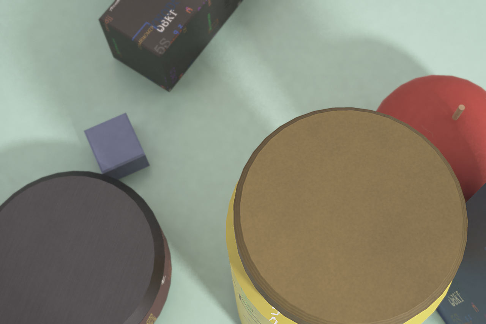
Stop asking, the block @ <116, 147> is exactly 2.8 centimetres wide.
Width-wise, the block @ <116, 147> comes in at 2.8 centimetres.
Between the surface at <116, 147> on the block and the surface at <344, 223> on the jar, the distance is 21.5 centimetres.
